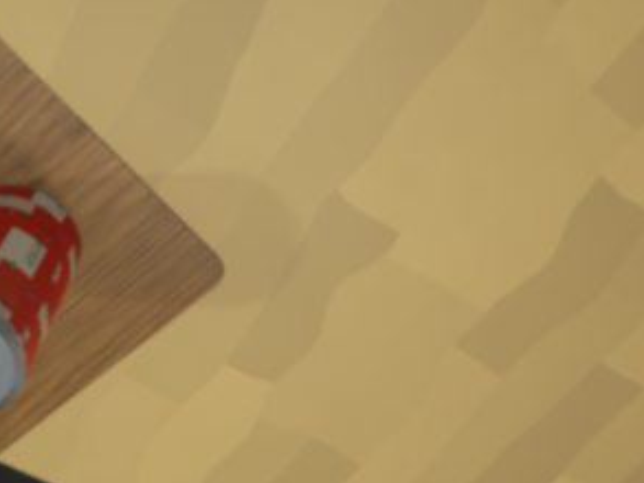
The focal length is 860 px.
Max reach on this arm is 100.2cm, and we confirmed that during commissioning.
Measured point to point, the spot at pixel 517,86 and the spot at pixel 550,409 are 21.2cm apart.
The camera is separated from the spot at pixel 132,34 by 43.3cm.
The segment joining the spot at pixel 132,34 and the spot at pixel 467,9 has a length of 16.4cm.
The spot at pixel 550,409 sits 54cm from the camera.
